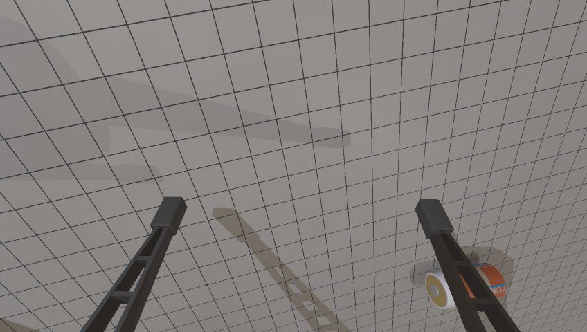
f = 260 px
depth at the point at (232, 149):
13.3 centimeters
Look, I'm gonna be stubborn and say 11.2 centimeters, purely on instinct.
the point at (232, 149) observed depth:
13.3 centimeters
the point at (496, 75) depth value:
14.1 centimeters
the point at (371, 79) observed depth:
13 centimeters
